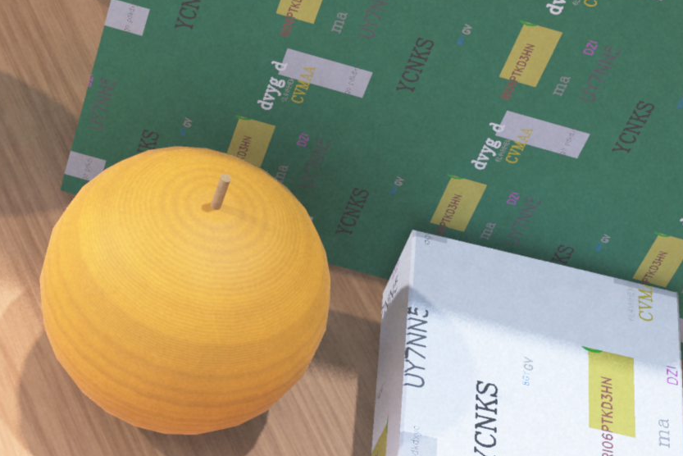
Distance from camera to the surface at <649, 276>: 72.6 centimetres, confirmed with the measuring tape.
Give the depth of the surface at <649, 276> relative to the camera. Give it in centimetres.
It's 72.6 centimetres.
